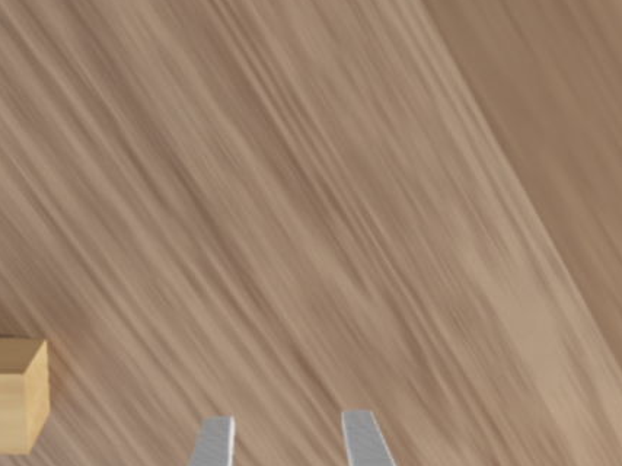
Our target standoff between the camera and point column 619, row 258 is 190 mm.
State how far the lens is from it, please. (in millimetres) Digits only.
262
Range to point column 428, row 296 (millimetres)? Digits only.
260
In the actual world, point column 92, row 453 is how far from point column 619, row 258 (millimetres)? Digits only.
186
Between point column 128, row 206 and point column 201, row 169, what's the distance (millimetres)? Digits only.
25
